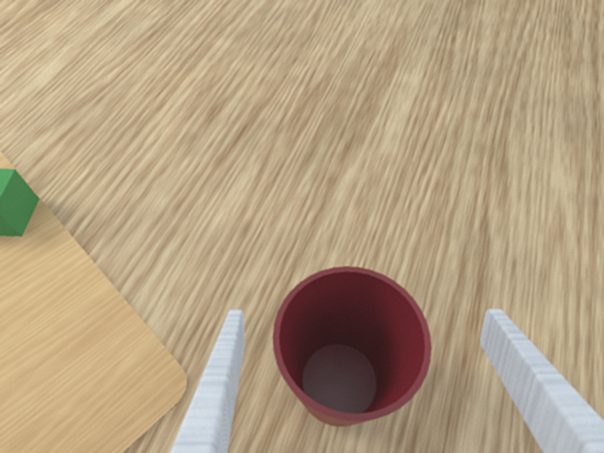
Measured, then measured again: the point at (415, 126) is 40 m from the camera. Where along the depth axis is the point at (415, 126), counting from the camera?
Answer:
About 39.6 cm, going by the photo. Is 40 m a typo?
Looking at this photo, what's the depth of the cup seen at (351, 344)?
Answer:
About 27.9 cm.
